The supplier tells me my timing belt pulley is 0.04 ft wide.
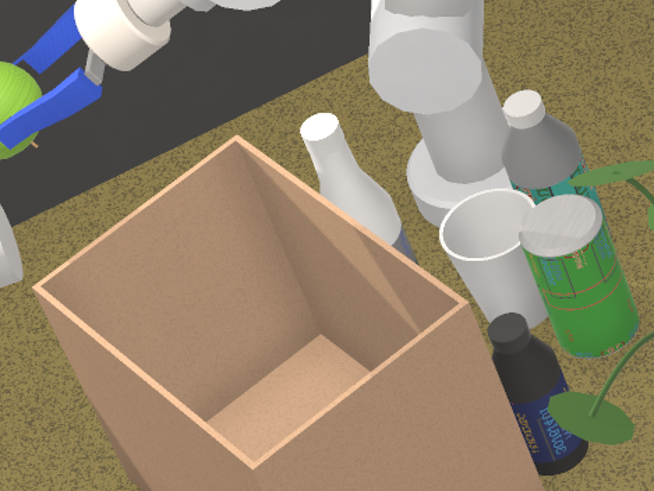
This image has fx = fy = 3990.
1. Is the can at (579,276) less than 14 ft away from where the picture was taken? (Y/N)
Y
